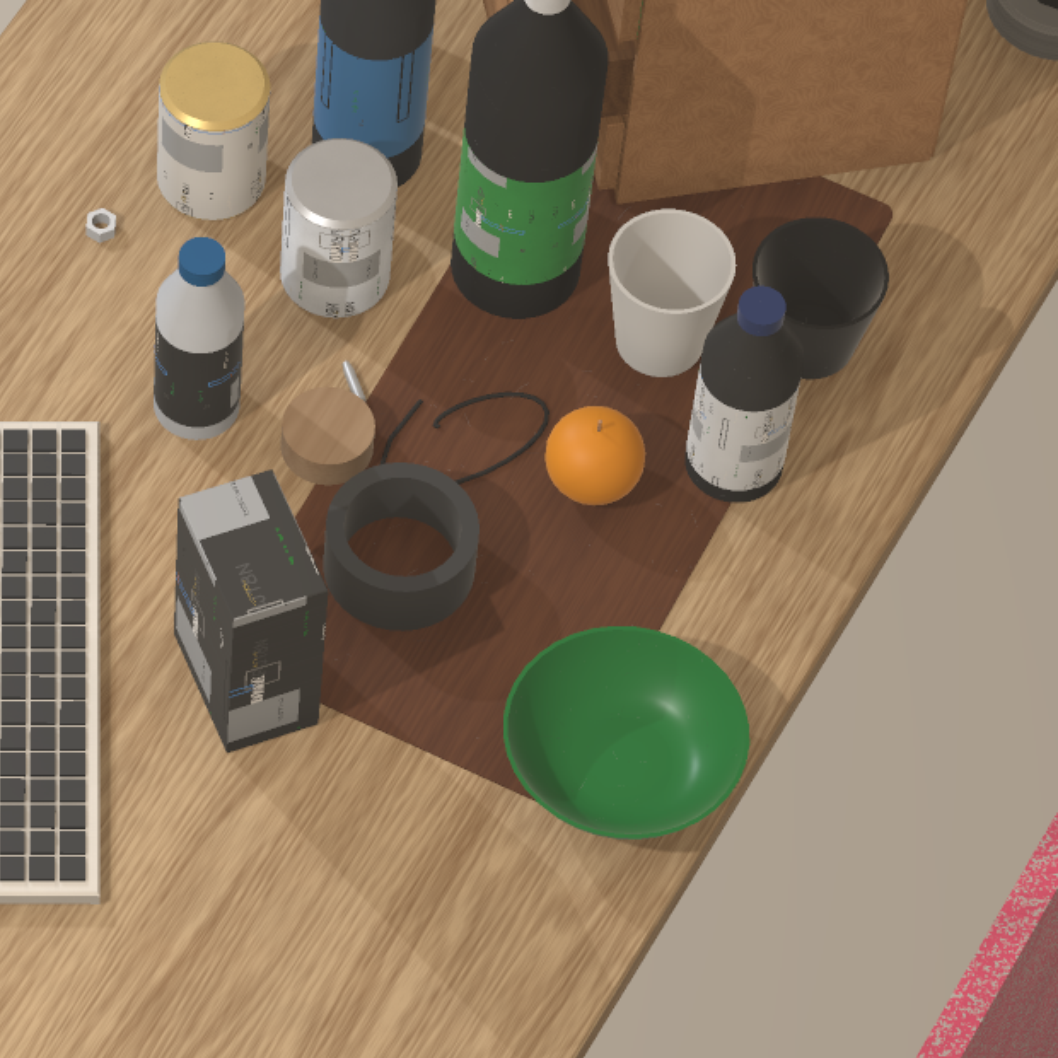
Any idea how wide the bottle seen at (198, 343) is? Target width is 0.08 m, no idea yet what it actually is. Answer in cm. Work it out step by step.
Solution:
Distance ≈ 376.7 cm
Endpoints: (156, 337), (242, 339)
Apparent size = √((242 − 156)² + (339 − 337)²) = 86 px
Focal length ≈ 5820 px
True size = distance × apparent size ÷ focal length = 376.7 × 86 ÷ 5820 = 5.6 cm
